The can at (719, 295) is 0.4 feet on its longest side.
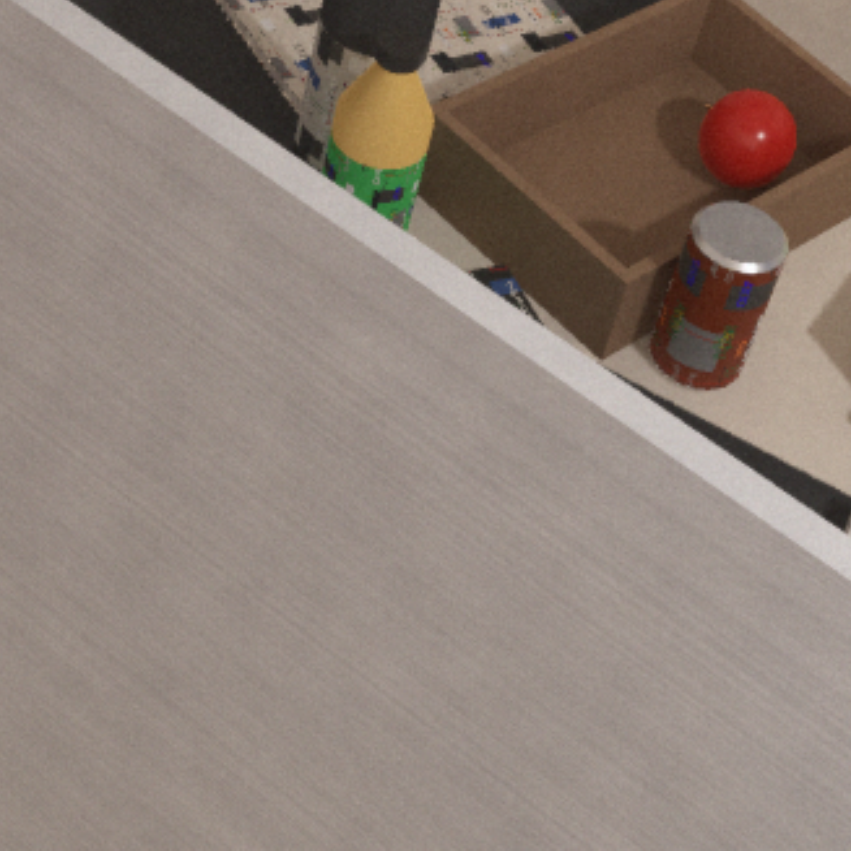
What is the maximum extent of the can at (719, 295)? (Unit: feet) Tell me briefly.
The longest visible dimension of the can at (719, 295) is 0.4 feet.
